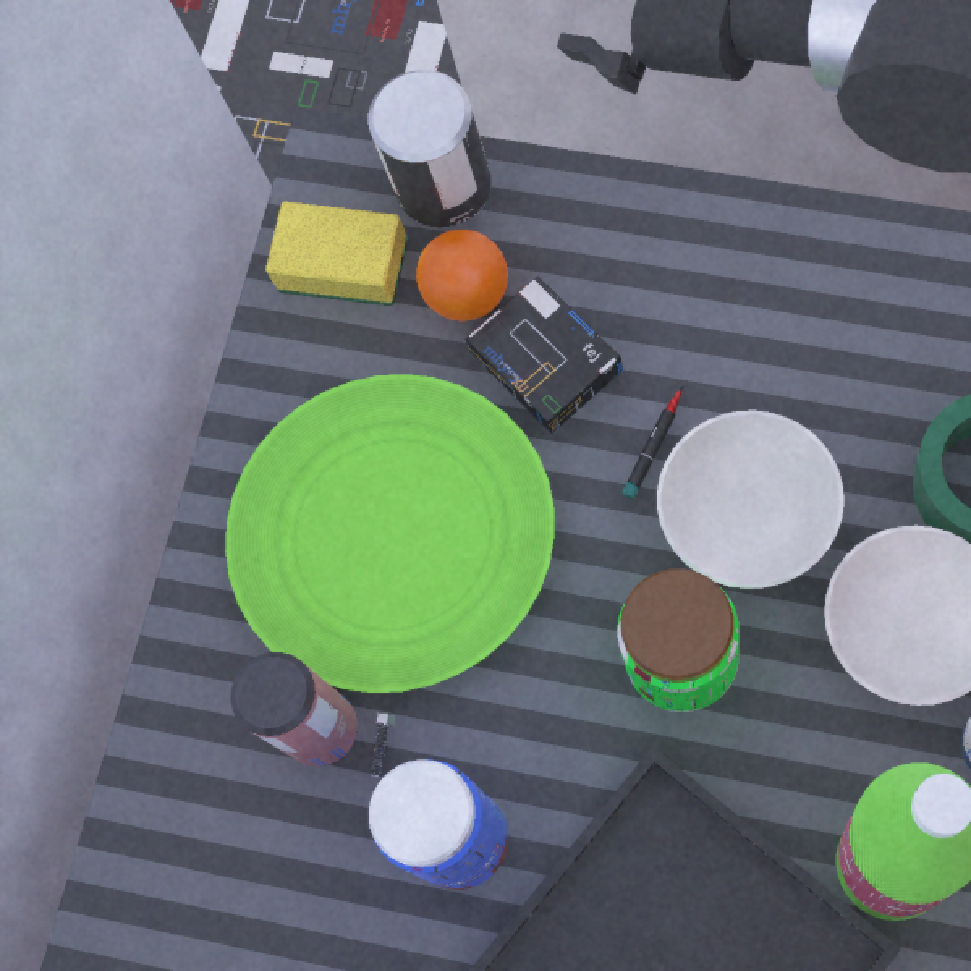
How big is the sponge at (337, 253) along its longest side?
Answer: Approx. 0.096m.
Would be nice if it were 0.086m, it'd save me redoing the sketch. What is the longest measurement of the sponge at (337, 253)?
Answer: Approx. 0.096m.
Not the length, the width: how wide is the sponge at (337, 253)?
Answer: Approx. 0.067m.
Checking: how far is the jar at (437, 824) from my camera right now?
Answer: Approx. 1.004m.
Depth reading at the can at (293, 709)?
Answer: Approx. 1.049m.
